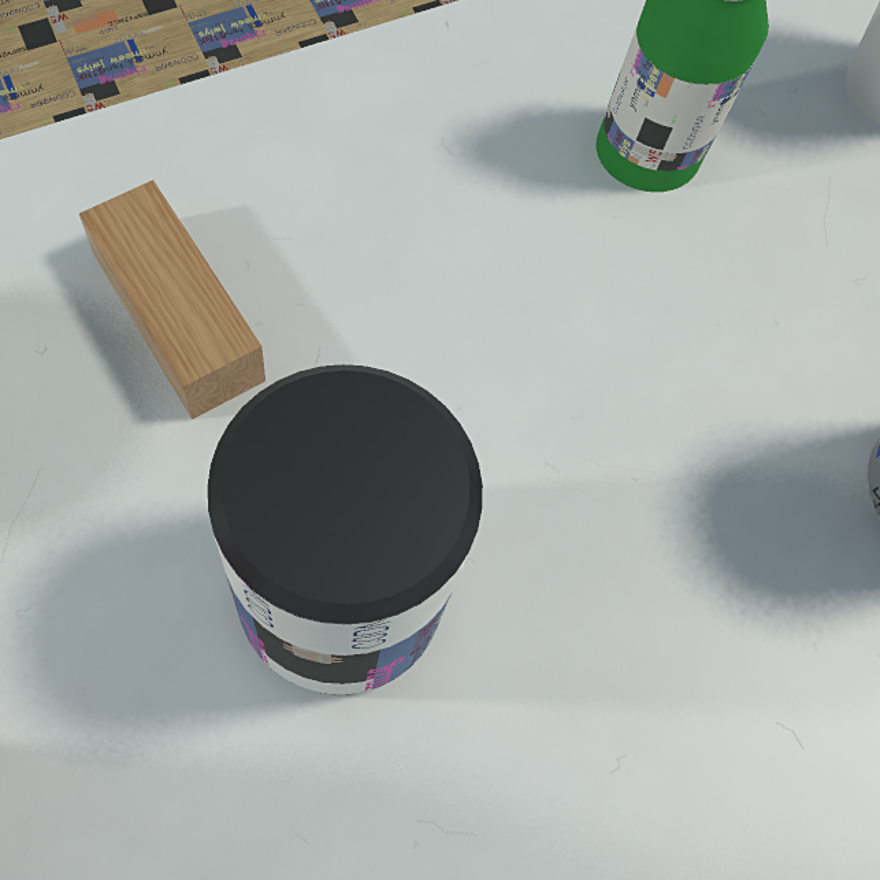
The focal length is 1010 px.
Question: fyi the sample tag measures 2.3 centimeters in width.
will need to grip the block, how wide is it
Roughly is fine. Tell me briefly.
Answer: The physical width of the block comes out to 4 centimeters.

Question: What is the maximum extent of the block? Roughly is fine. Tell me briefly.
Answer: The overall length of the block works out to 9 centimeters.

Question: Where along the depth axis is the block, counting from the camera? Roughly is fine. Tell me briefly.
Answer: The range from the camera to the block is 39 centimeters.

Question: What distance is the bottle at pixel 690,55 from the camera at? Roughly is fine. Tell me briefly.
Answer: The bottle at pixel 690,55 sits 38 centimeters from the camera.

